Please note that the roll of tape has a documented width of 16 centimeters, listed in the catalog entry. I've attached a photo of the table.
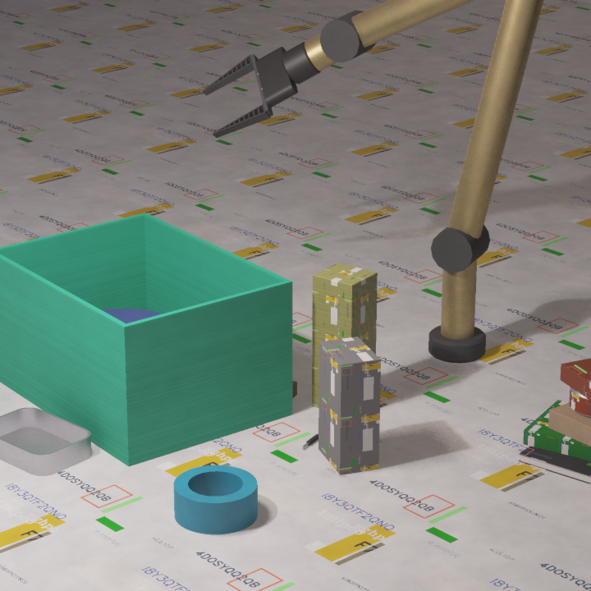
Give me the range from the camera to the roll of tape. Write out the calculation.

Actual size: about 16.0 cm (your figure)
Opposite edges: (174, 499), (257, 499)
Size in the image = 257 - 174 = 83 px
Focal length: about 1940 px
Distance from the camera = focal length * actual size / size in the image = 1940 * 16.0 / 83 = 374.0 cm
